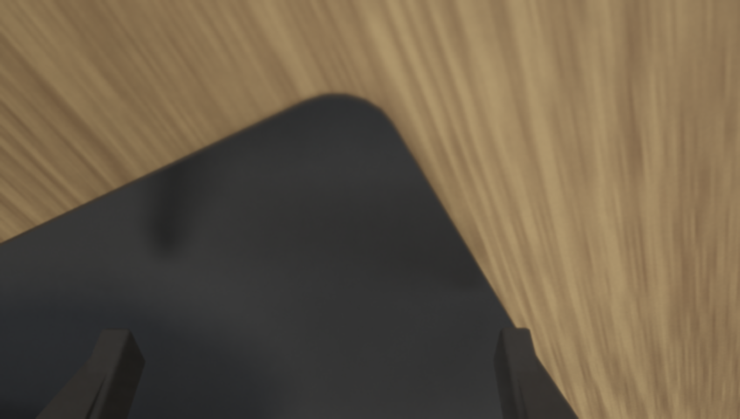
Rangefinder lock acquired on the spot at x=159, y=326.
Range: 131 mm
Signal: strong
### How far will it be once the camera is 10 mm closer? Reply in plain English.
It works out to 121 mm.

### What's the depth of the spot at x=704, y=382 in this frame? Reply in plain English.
The scene depth at the spot at x=704, y=382 is 151 mm.

